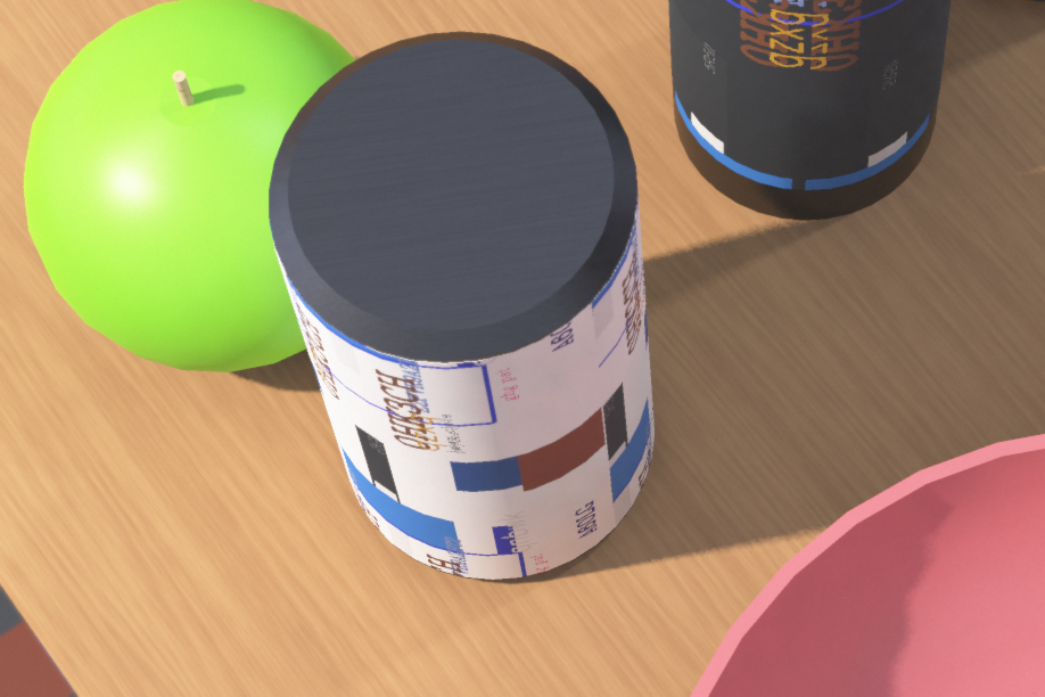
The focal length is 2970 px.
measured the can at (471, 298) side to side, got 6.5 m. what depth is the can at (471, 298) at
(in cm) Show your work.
6.5 m can't be right, so I'll go by the picture.
Physical span ~ 6.5 cm
Edge pixels: (297, 318), (645, 293)
Span in the image = sqrt((645 - 297)**2 + (318 - 293)**2) = 349 px
Depth = focal length * physical span / span in the image = 2970 * 6.5 / 349 = 55.3 cm
